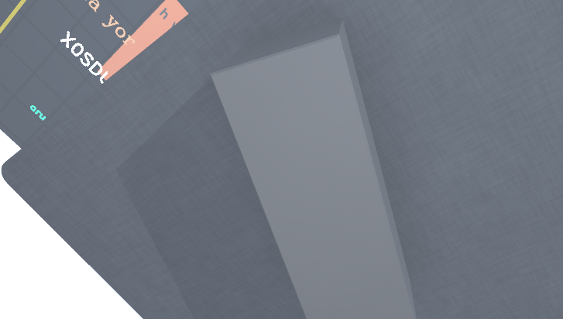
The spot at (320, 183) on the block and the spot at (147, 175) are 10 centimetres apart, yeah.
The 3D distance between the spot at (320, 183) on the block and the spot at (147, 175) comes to 10 centimetres.
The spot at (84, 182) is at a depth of 22.2 centimetres.
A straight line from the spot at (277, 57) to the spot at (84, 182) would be 13.7 centimetres long.
